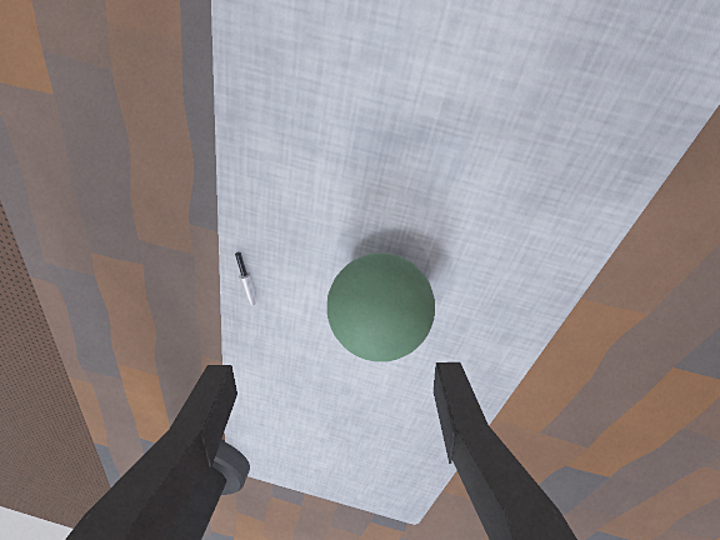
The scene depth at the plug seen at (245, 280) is 27.4 cm.
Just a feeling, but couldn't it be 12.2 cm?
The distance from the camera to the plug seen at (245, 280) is 27.4 cm.
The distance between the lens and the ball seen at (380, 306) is 20.3 cm.
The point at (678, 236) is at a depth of 21 cm.
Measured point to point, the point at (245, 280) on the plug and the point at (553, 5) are 22 cm apart.
